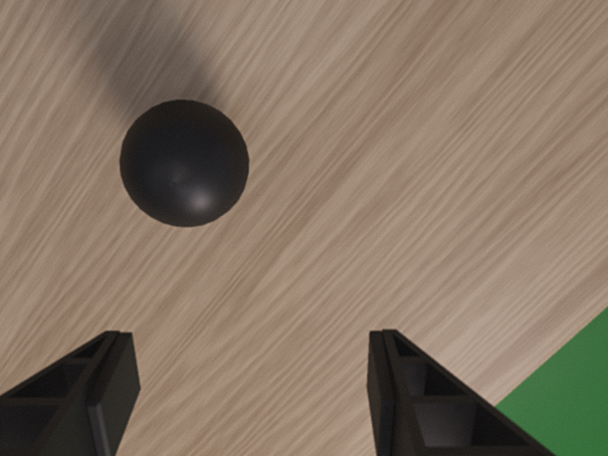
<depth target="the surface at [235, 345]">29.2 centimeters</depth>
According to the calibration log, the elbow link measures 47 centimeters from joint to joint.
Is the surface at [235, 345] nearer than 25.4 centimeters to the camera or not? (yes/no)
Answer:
No
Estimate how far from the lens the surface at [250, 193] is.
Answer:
26.1 centimeters.
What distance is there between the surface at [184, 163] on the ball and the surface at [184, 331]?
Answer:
It comes to 11.4 centimeters.
